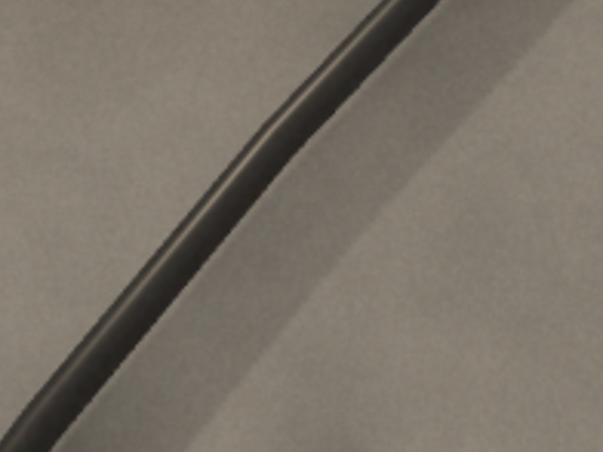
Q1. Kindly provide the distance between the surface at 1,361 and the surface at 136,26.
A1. 55 millimeters

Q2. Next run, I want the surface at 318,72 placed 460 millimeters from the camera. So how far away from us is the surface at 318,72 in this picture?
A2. 201 millimeters

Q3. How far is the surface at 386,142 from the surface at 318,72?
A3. 16 millimeters

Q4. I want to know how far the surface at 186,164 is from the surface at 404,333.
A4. 41 millimeters

